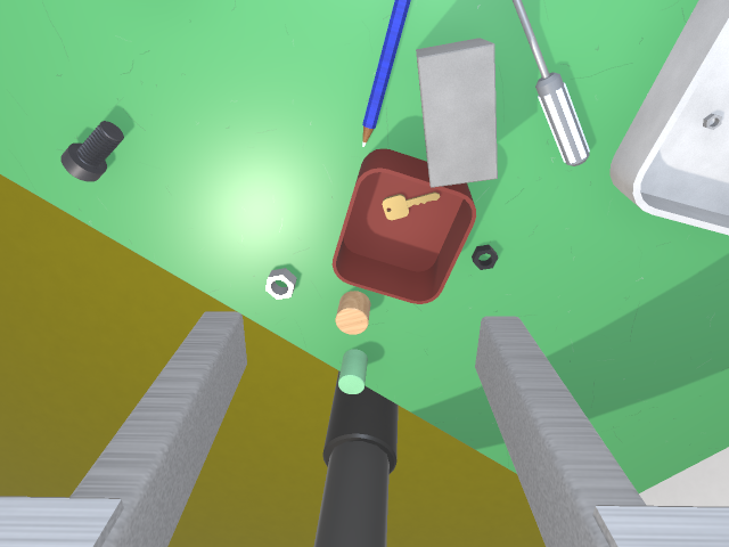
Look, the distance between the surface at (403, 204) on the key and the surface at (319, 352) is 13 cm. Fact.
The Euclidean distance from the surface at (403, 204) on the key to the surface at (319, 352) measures 13 cm.
